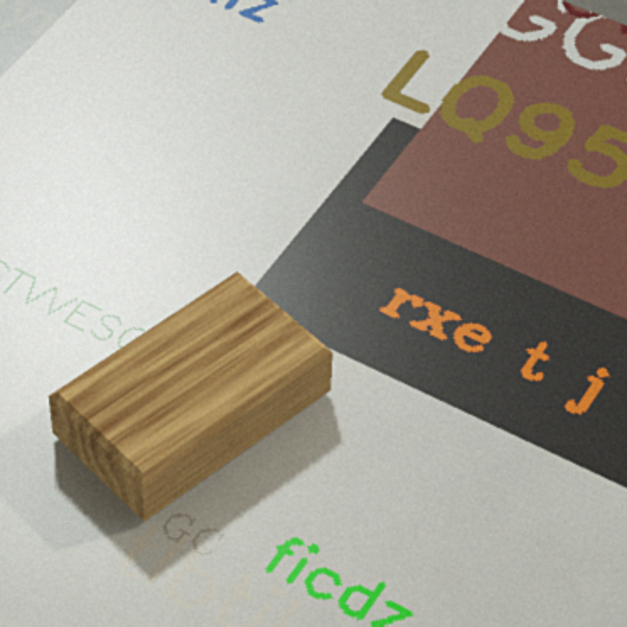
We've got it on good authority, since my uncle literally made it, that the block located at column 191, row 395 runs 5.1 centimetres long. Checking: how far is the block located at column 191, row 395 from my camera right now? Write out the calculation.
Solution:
True size ≈ 5.1 cm (as stated)
Edge pixels: (86, 465), (292, 321)
Size in the image = √((292 − 86)² + (465 − 321)²) = 251 px
Focal length ≈ 2170 px
Distance = focal length × true size / size in the image = 2170 × 5.1 / 251 = 44.1 cm
